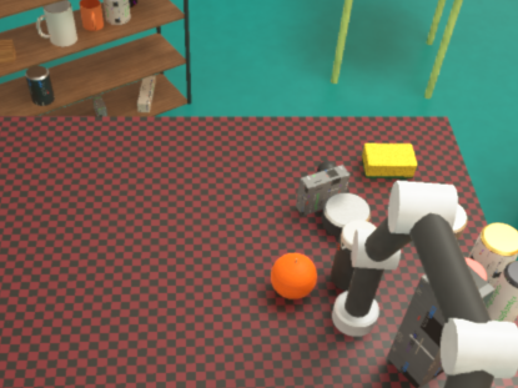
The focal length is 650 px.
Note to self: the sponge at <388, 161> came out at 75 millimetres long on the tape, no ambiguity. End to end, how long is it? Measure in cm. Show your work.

Real size: about 7.5 cm, as given
Answer: 7.5 cm
